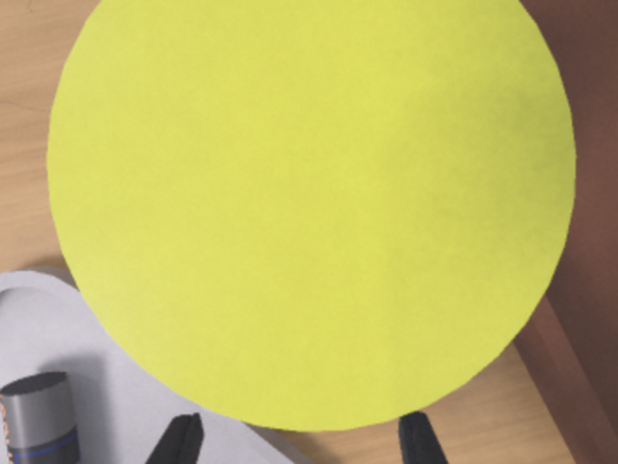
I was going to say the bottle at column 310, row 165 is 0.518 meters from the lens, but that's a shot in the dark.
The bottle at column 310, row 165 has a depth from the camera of 0.025 meters.
